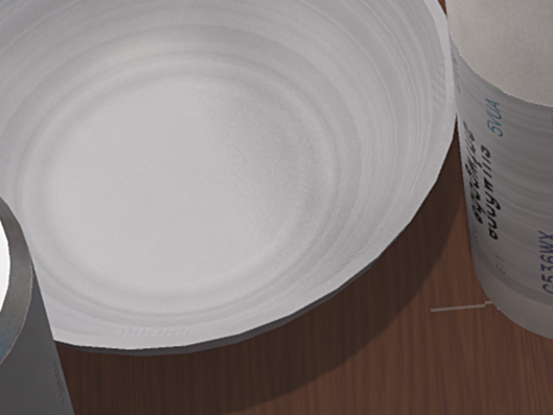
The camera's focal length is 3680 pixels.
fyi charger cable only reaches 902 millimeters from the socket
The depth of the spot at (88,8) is 936 millimeters.
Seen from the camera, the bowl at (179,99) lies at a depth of 930 millimeters.
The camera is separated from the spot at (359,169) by 905 millimeters.
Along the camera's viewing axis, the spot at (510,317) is 885 millimeters out.
